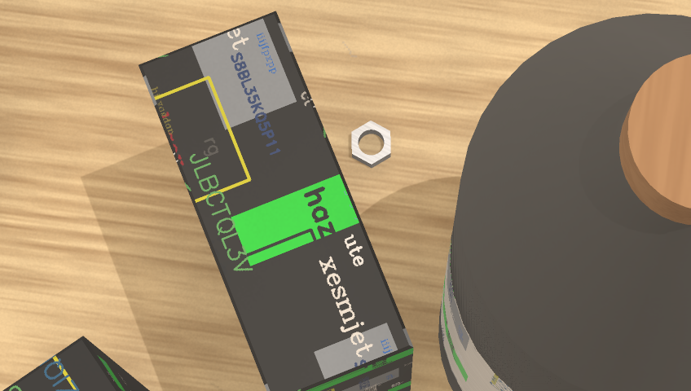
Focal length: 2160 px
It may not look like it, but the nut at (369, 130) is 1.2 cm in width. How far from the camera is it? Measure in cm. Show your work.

True span = 1.2 cm, as given
Edge pixels: (352, 144), (390, 143)
Apparent span = sqrt((390 - 352)^2 + (144 - 143)^2) = 38 px
Depth = focal length * true span / apparent span = 2160 * 1.2 / 38 = 68.2 cm
